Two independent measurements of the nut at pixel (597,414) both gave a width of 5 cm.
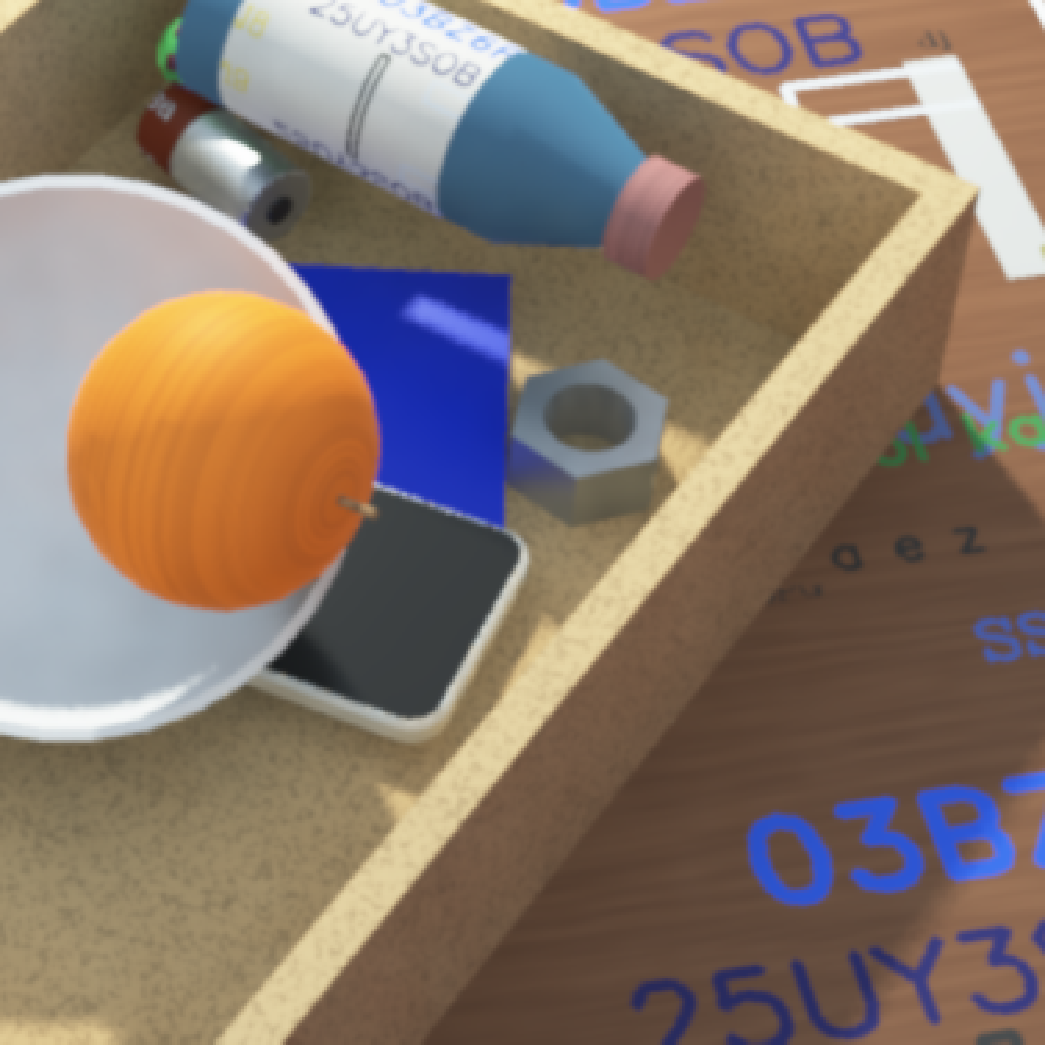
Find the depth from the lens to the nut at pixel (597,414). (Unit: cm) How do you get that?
True span ~ 5.0 cm (given)
Edges: (513, 427), (657, 456)
Apparent span = sqrt((657 - 513)**2 + (456 - 427)**2) = 147 px
Focal length ~ 3300 px
Depth = focal length * true span / apparent span = 3300 * 5.0 / 147 = 112.2 cm
